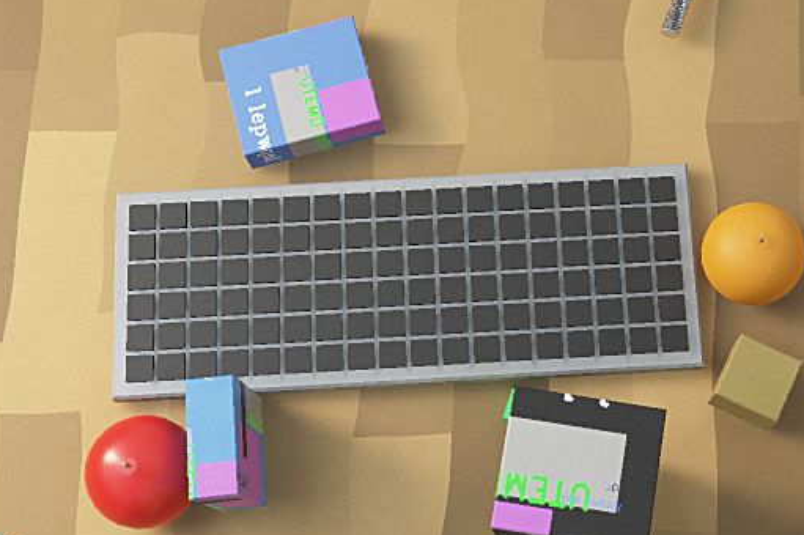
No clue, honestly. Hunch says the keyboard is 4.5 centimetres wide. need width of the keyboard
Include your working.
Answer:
Depth ~ 84.9 cm
Endpoints: (397, 179), (408, 383)
Size in pixels = sqrt((408 - 397)**2 + (383 - 179)**2) = 204 px
Focal length ~ 1380 px
Actual size = depth * size in pixels / focal length = 84.9 * 204 / 1380 = 12.6 cm
